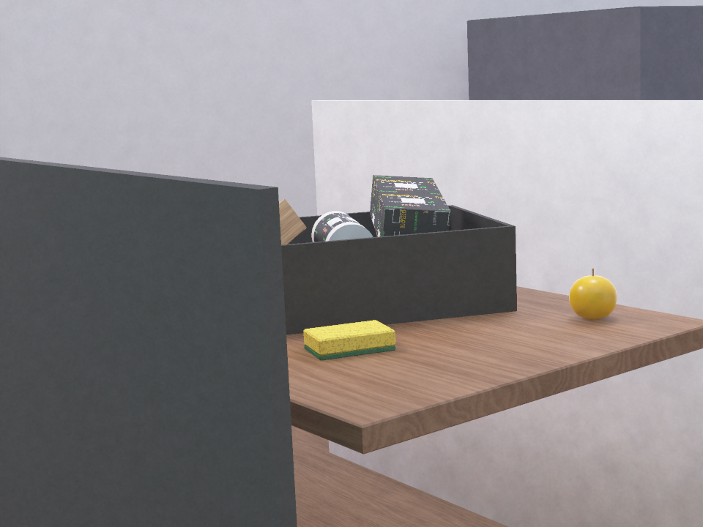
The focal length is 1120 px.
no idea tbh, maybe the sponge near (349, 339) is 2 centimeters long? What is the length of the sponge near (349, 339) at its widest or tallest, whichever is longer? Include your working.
Distance from the camera ≈ 138.0 cm
Edge pixels: (304, 345), (395, 334)
Apparent size = sqrt((395 - 304)^2 + (345 - 334)^2) = 92 px
Physical size = distance from the camera * apparent size / focal length = 138.0 * 92 / 1120 = 11.3 cm
